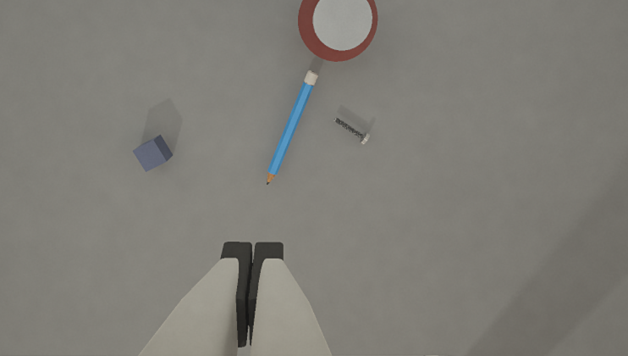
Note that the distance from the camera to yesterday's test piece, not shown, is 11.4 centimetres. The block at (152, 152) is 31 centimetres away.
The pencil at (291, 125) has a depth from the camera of 31.7 centimetres.
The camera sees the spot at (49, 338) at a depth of 37.3 centimetres.
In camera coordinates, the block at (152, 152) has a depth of 31 centimetres.
